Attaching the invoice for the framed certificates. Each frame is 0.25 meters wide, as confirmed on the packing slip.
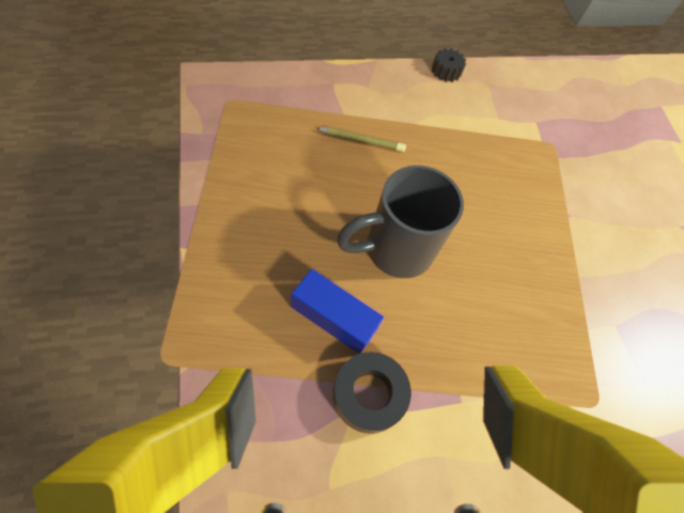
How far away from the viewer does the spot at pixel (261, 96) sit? The spot at pixel (261, 96) sits about 0.533 meters away.
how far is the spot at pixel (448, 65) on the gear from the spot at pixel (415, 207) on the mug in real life 0.217 meters
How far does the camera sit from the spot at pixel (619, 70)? It's roughly 0.622 meters from the lens.
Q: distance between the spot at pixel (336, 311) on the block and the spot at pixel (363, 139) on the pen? Roughly 0.212 meters.
